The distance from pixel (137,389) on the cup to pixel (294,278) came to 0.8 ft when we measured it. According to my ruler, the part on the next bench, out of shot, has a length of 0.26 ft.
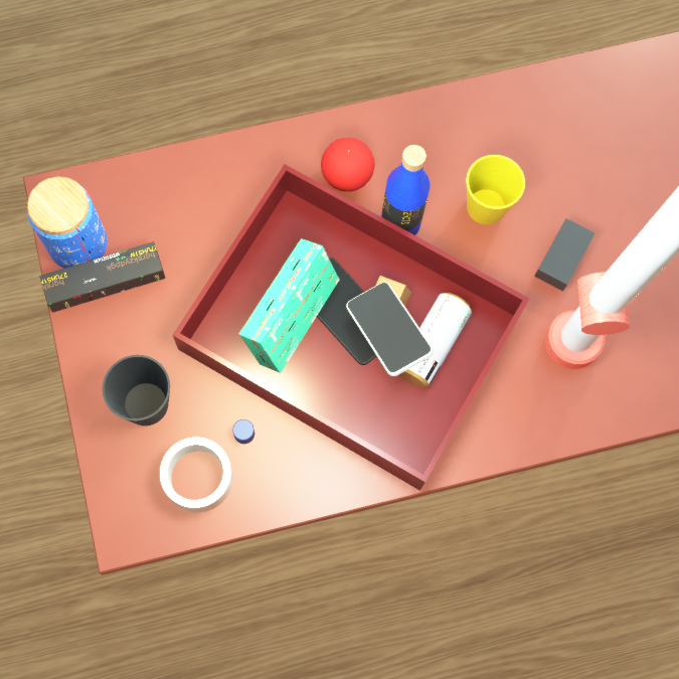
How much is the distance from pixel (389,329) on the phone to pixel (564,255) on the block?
0.9 ft
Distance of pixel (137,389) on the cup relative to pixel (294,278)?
0.8 ft
